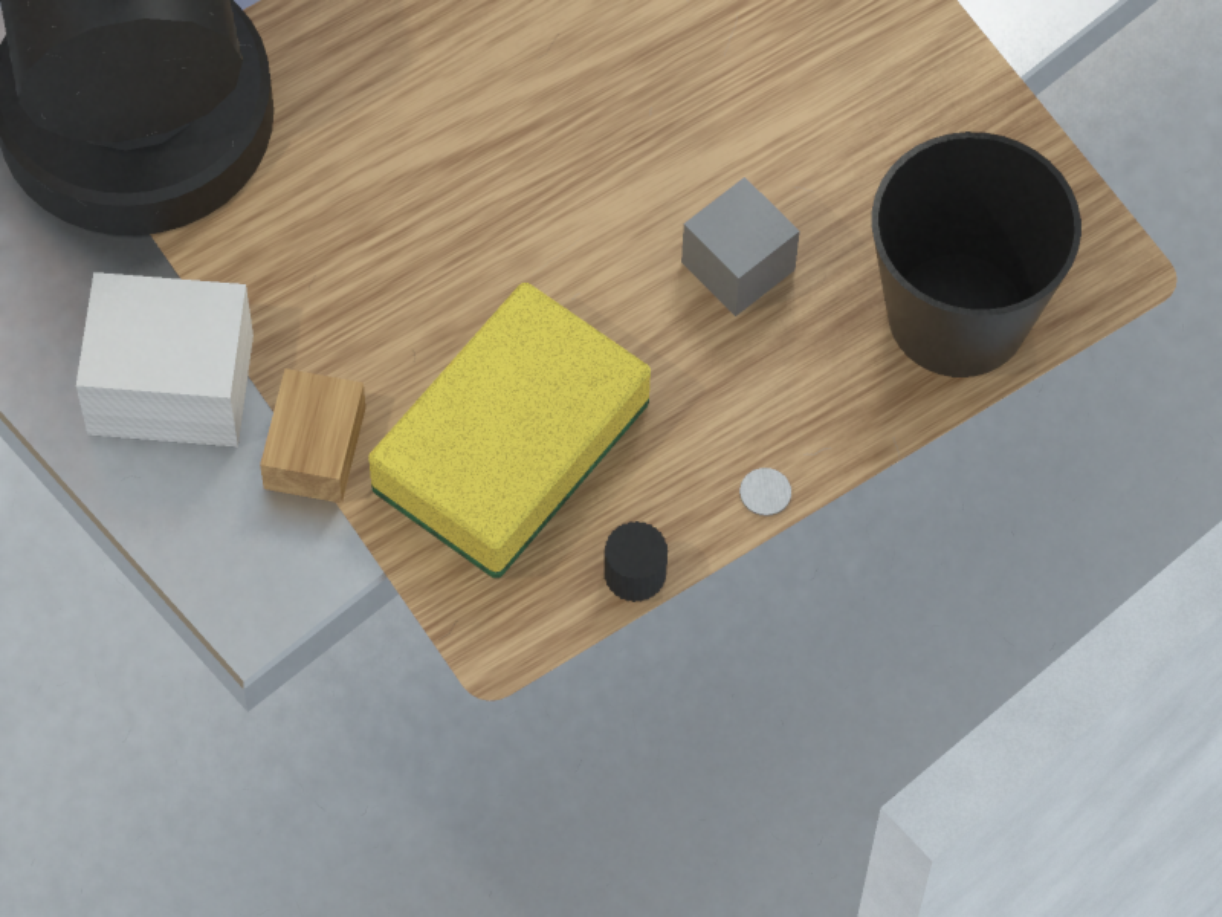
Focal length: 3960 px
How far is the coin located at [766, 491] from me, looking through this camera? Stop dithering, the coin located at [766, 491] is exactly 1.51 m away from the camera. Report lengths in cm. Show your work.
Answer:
Depth = 151.0 cm, as given
So the depth is 151.0 cm.
